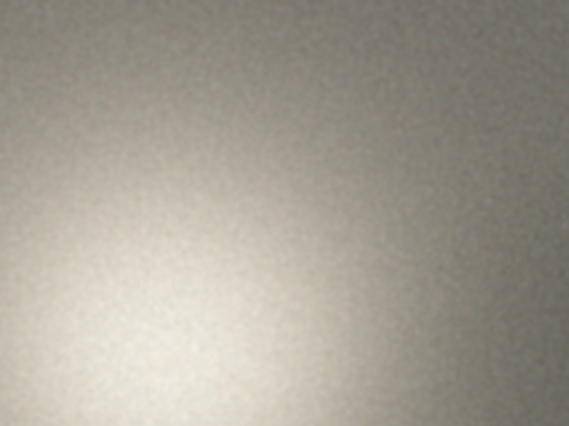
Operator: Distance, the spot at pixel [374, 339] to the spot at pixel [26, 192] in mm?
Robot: 42 mm
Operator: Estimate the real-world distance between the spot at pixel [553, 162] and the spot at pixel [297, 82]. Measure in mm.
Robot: 31 mm
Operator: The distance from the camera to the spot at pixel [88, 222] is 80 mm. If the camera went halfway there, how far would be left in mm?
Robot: 40 mm
